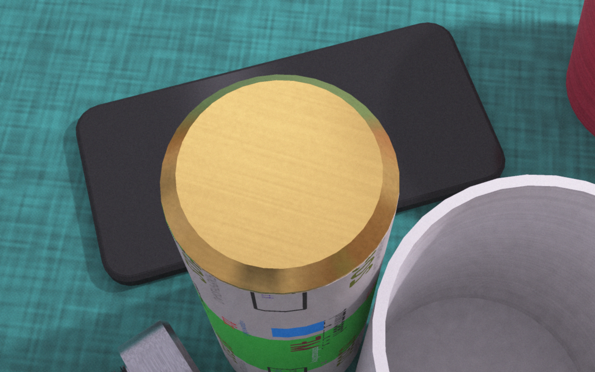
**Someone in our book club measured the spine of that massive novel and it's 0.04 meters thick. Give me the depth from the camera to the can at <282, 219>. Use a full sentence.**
In camera coordinates, the can at <282, 219> has a depth of 0.17 meters.

